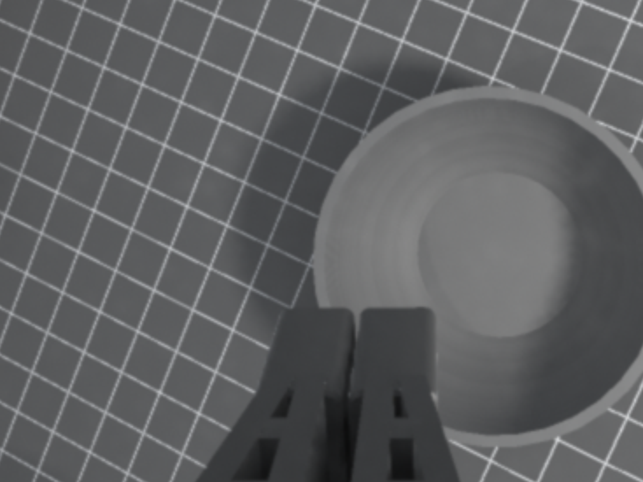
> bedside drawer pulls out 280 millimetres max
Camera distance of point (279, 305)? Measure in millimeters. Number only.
268
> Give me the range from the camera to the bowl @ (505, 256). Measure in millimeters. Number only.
241
